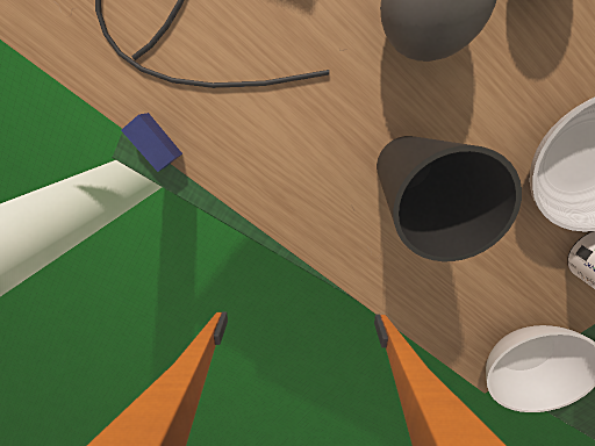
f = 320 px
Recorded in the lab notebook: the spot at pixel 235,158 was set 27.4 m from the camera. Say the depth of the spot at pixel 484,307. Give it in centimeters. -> Roughly 32.4cm.
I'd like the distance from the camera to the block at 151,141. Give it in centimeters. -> Roughly 25.4cm.
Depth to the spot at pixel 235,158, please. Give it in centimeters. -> That 27.4 m doesn't fit this picture. I'd estimate 27.4cm.
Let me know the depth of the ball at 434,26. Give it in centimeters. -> Roughly 17.8cm.
